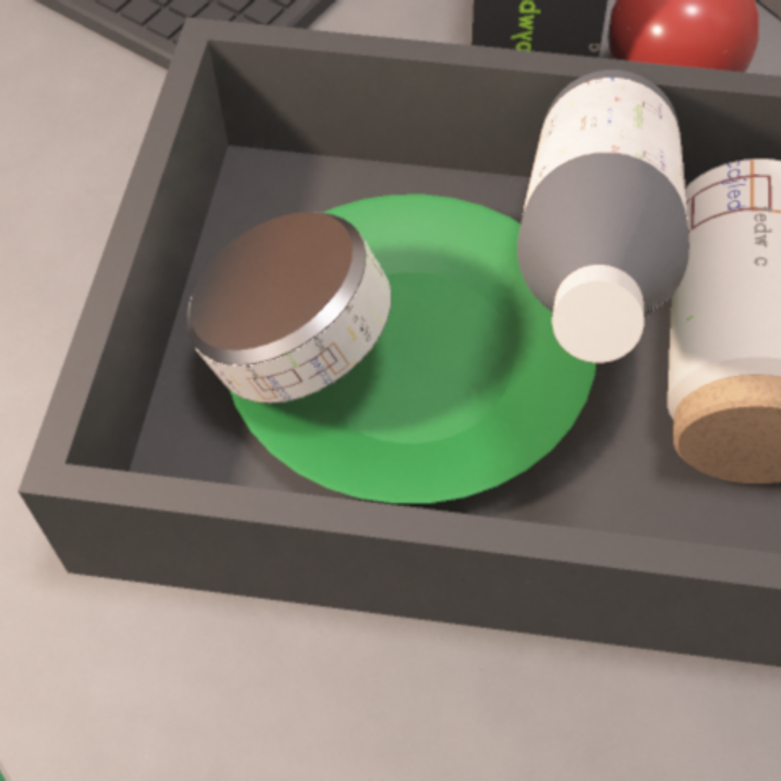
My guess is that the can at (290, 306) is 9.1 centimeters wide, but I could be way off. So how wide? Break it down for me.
Distance from the camera ≈ 50.2 cm
Edges: (212, 365), (368, 248)
Size in the image = sqrt((368 - 212)^2 + (365 - 248)^2) = 195 px
Focal length ≈ 1220 px
Real size = distance from the camera * size in the image / focal length = 50.2 * 195 / 1220 = 8.0 cm
